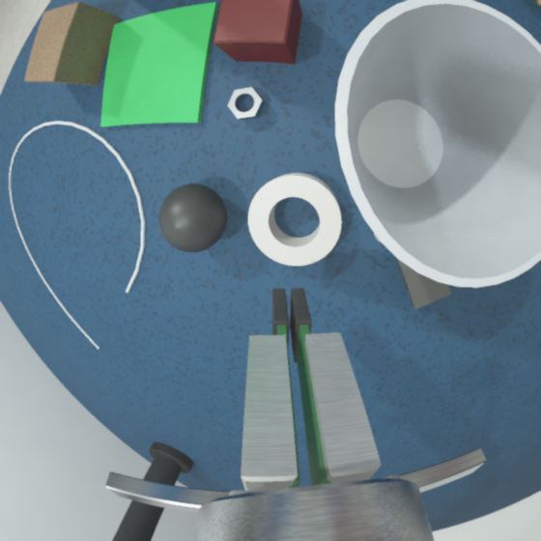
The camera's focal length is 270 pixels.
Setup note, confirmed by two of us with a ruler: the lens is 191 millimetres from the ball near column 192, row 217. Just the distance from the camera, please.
191 millimetres
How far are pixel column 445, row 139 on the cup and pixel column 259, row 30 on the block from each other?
159 millimetres
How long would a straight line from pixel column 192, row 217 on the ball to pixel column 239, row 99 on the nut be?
106 millimetres
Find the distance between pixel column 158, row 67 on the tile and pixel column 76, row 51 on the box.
94 millimetres
